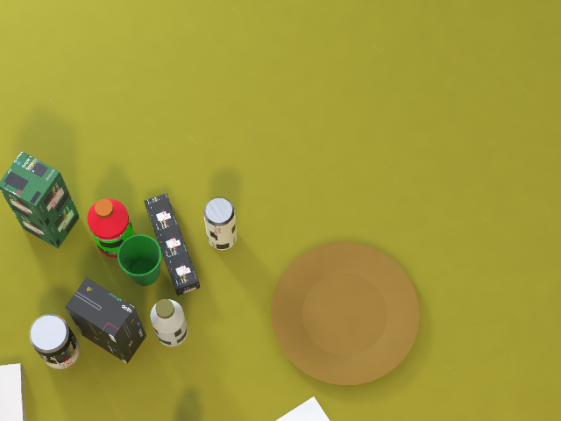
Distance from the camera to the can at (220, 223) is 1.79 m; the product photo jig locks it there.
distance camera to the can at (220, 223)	1.79 m
